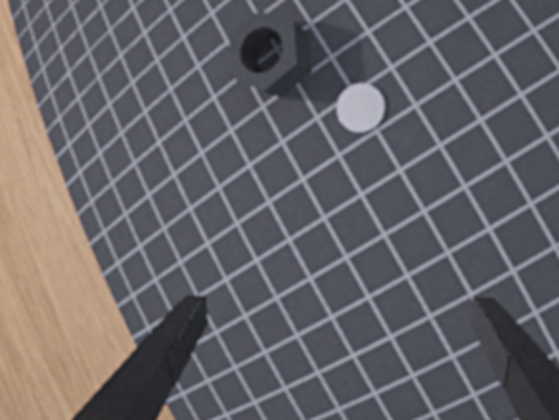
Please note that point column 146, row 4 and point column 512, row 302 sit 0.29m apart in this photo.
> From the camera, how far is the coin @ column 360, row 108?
Roughly 0.27m
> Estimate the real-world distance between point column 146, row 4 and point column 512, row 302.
0.29m
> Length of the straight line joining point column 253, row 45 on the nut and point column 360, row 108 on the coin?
Roughly 0.07m
